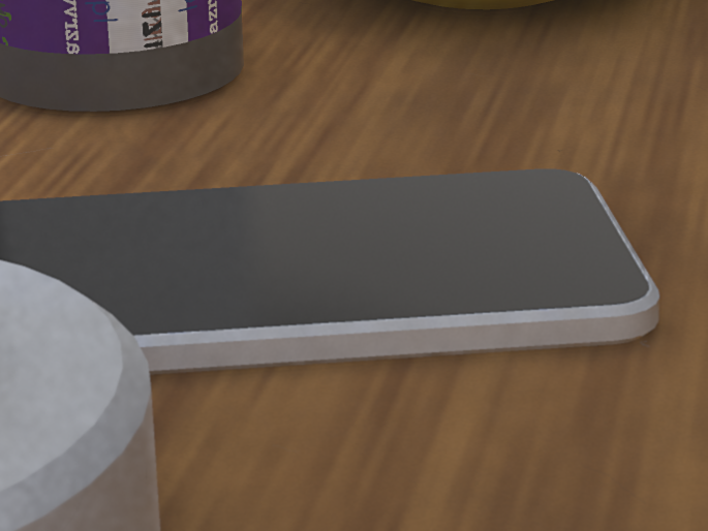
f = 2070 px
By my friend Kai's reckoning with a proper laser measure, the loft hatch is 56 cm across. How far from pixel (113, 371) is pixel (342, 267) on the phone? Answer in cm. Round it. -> 11 cm
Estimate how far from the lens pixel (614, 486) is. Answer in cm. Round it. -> 34 cm
